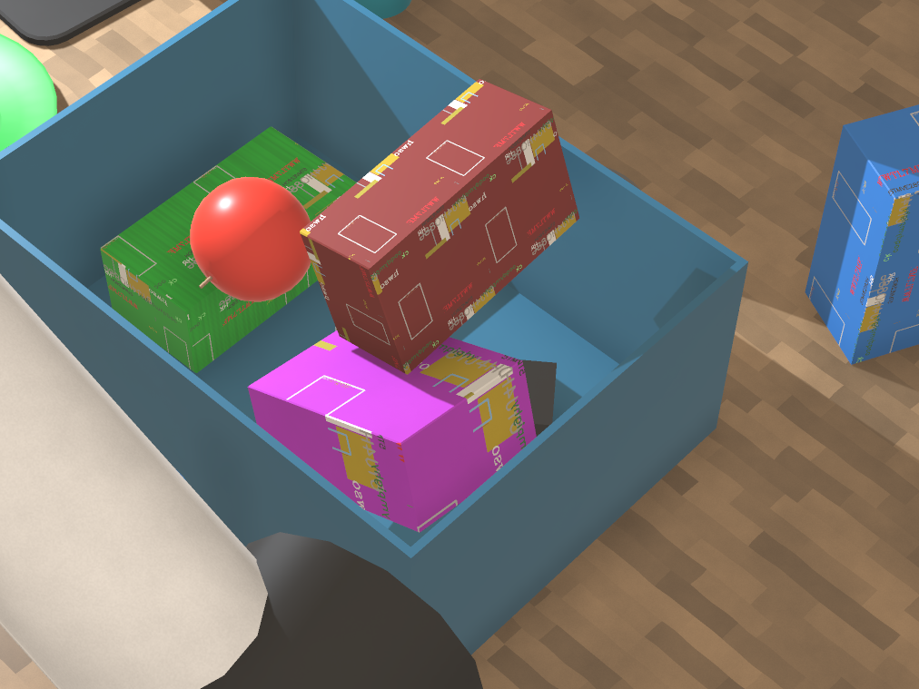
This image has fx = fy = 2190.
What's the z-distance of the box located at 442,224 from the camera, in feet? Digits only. 4.3
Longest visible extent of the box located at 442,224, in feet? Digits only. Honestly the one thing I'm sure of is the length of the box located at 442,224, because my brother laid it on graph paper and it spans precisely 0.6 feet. 0.6
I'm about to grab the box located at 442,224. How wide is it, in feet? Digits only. 0.4
